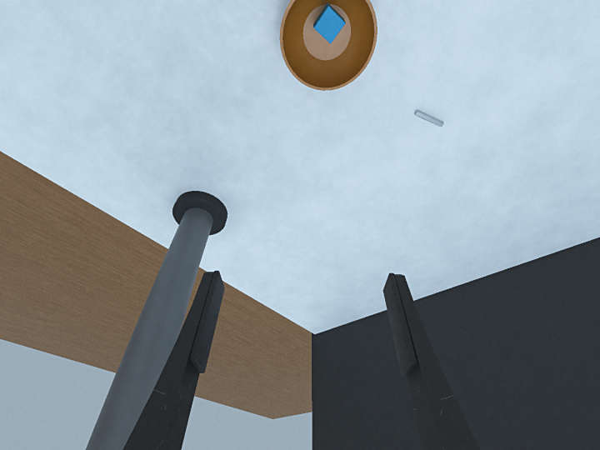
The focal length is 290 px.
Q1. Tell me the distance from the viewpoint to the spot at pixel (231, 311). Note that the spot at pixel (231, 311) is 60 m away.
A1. It looks closer to 2.612 m, so I'd double-check that 60 m.

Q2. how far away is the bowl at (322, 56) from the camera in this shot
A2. 0.332 m

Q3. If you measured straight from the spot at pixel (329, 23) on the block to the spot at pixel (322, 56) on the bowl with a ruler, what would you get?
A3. 0.043 m

